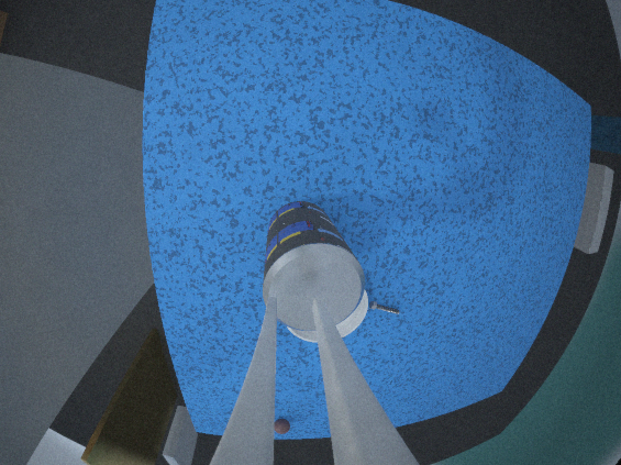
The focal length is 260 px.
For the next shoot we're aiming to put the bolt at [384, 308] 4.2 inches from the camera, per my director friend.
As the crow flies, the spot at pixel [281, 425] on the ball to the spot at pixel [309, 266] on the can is 15 inches.
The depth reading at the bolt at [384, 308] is 12.4 inches.
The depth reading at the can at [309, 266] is 6 inches.
